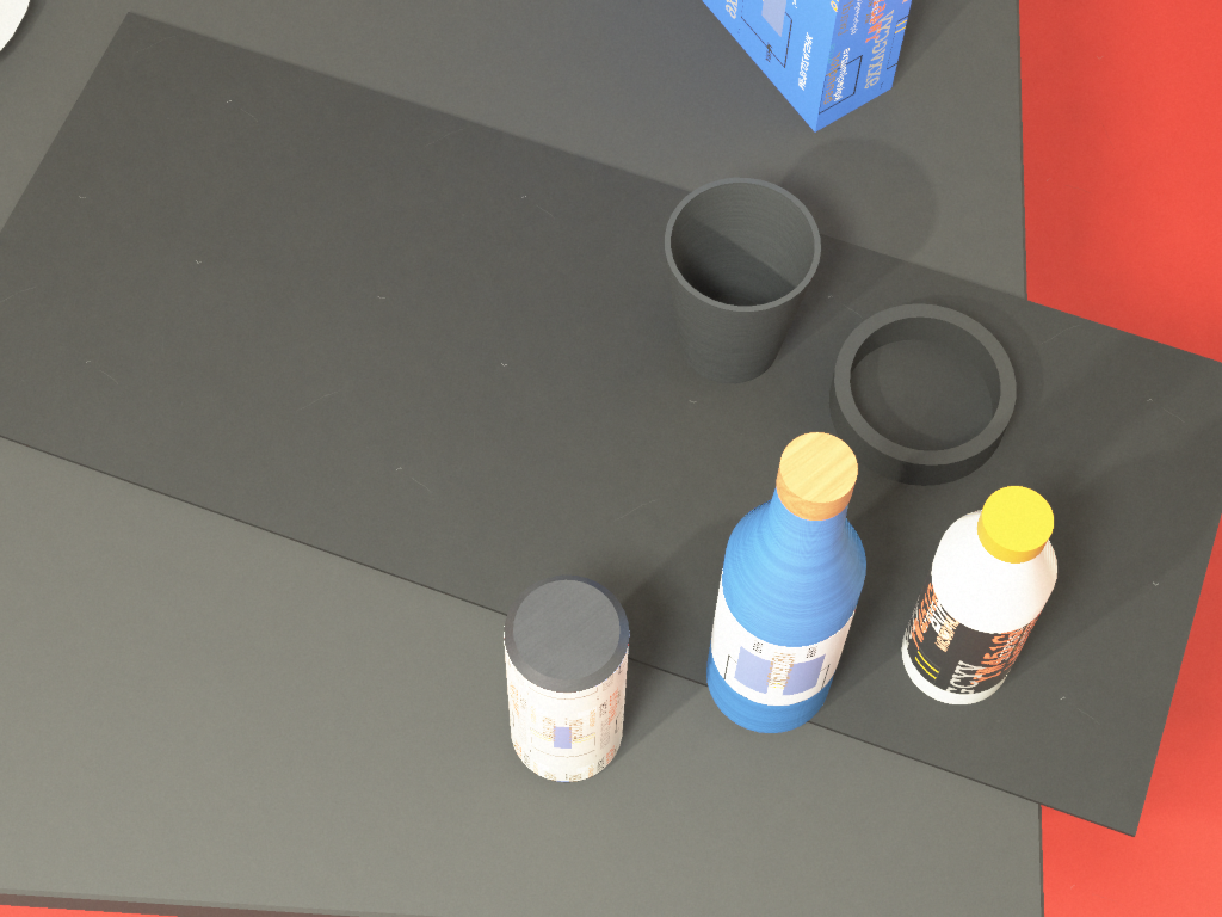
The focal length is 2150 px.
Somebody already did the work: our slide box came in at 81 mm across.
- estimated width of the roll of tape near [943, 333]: 90 mm.
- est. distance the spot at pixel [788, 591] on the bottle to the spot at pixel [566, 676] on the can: 99 mm.
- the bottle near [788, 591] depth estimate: 883 mm.
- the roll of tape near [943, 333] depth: 1106 mm.
